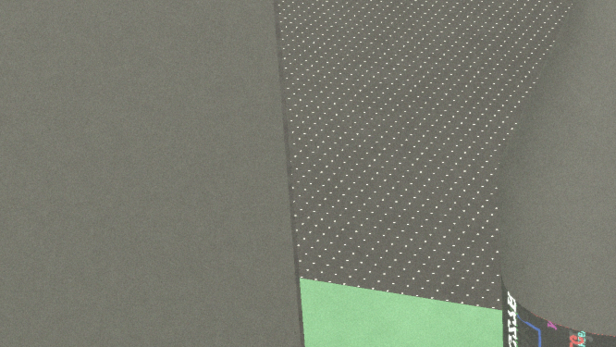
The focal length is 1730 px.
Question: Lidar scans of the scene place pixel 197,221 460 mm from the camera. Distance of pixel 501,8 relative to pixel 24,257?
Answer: 3122 mm

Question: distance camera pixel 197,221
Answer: 460 mm

